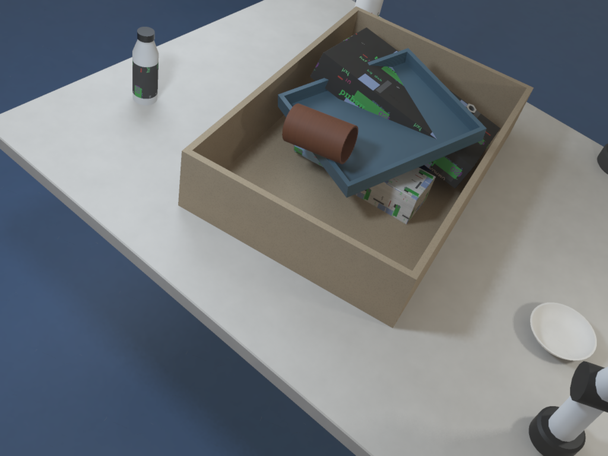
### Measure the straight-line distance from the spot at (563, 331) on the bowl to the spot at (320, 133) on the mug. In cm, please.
The distance is about 49.8 cm.

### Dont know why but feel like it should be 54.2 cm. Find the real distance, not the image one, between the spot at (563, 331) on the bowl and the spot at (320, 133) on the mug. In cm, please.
They're about 49.8 cm apart.

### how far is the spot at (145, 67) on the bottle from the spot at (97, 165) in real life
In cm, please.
Around 20.3 cm.

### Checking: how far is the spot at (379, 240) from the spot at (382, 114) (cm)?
Looks like 23.3 cm.

